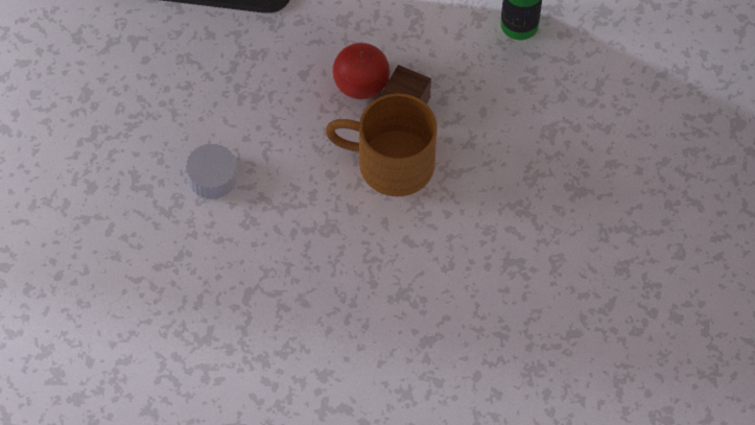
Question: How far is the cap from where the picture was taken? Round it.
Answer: Roughly 2.2 metres.

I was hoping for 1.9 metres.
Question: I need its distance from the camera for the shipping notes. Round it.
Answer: Roughly 2.2 metres.

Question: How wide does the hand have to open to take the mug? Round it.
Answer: Roughly 0.1 metres.

